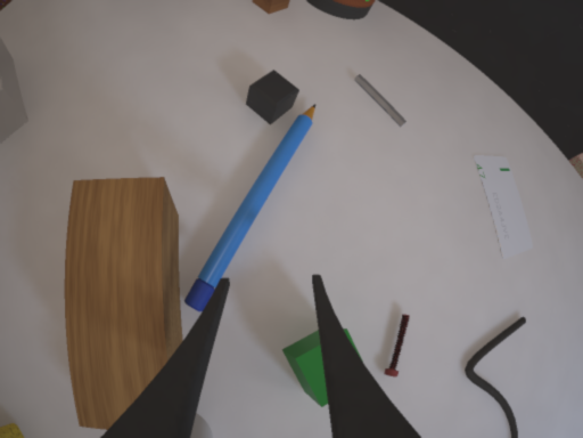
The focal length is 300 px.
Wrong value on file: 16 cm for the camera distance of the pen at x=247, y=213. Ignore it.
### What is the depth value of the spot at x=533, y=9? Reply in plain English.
The spot at x=533, y=9 sits about 30 cm away.

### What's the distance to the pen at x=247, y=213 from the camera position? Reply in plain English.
It's about 14 cm away.

